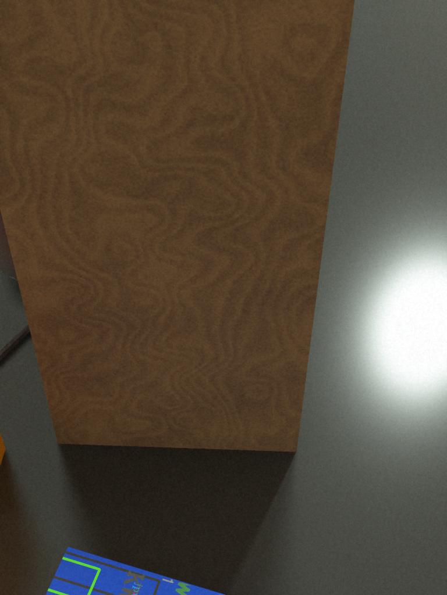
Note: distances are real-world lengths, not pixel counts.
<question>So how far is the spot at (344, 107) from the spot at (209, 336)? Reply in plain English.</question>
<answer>Somewhere around 0.457 m.</answer>
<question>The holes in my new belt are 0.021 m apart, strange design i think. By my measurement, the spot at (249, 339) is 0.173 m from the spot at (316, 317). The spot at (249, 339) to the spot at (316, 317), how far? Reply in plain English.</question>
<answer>I get 0.173 m.</answer>
